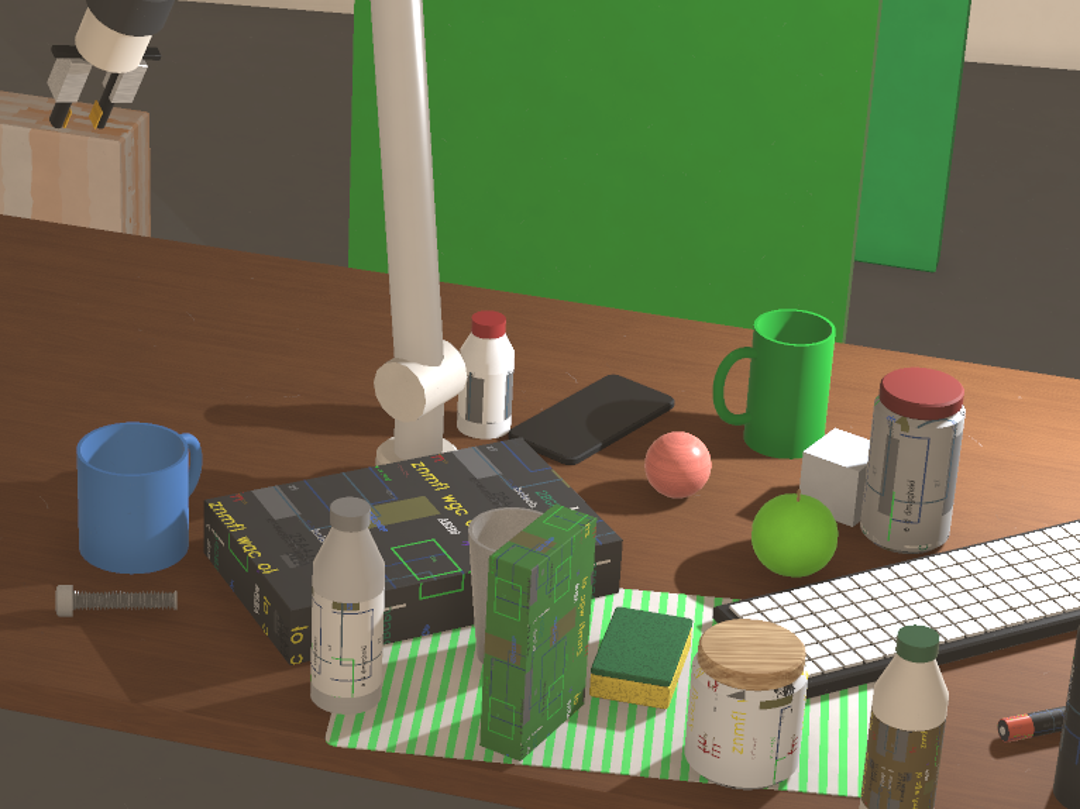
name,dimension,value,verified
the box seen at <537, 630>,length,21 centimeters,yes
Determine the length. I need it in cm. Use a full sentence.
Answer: Along its longest axis, the box seen at <537, 630> measures 21 centimeters.
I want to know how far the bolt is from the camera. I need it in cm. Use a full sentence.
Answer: The camera sees the bolt at a depth of 289 centimeters.
